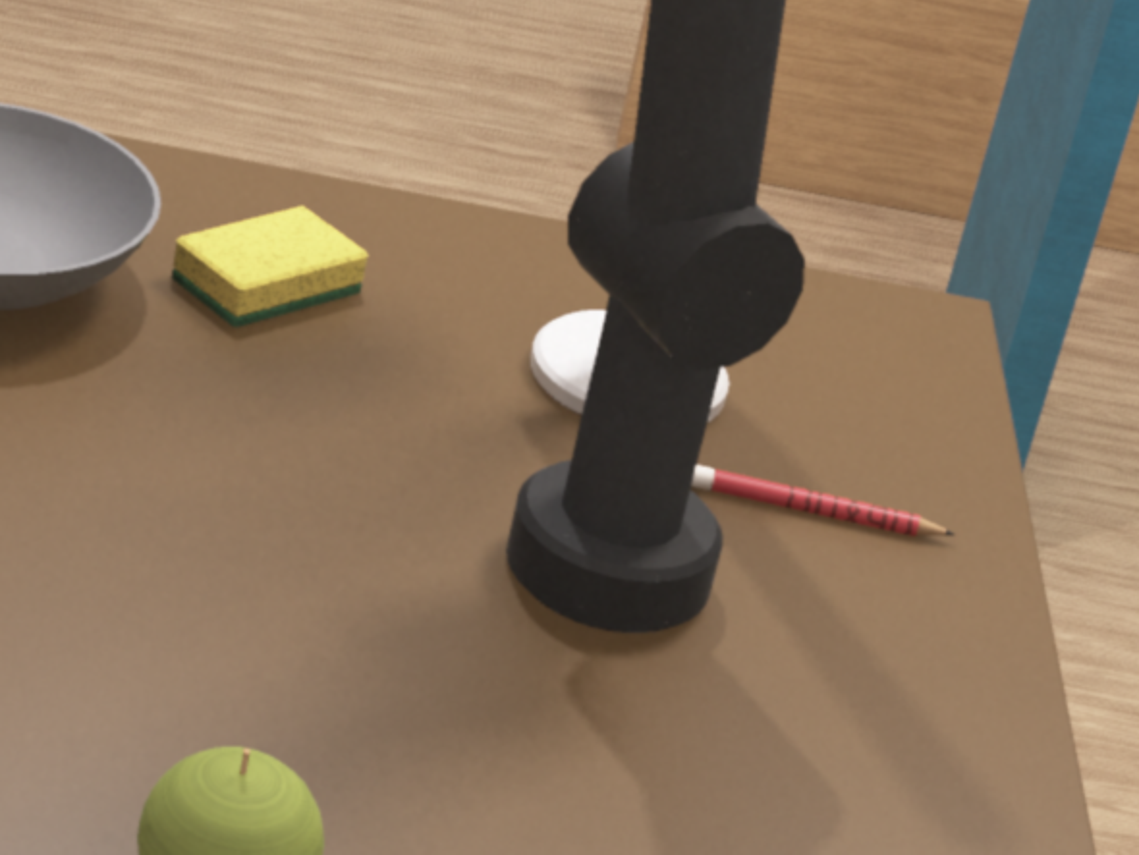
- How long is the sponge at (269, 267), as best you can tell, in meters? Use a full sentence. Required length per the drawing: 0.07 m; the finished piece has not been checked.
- The overall length of the sponge at (269, 267) works out to 0.09 m.
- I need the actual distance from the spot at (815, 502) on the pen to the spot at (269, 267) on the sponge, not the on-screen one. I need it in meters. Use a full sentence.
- Between the spot at (815, 502) on the pen and the spot at (269, 267) on the sponge, the distance is 0.3 m.
